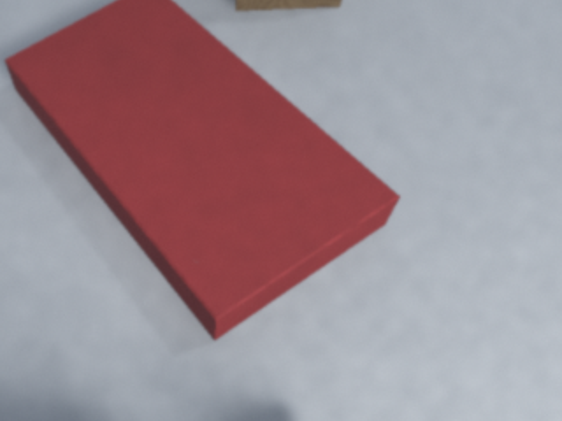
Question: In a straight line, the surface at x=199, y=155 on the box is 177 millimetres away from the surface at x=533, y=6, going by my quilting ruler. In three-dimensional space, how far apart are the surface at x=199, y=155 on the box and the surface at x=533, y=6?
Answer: 177 millimetres

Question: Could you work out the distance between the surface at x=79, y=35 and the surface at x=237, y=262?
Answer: 128 millimetres

